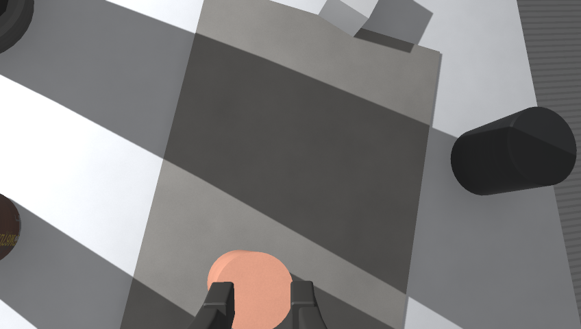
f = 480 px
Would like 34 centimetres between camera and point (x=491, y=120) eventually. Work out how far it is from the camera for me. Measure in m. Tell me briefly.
I'd estimate 0.43 metres.

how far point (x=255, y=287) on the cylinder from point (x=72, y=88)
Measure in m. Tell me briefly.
My estimate is 0.205 metres.

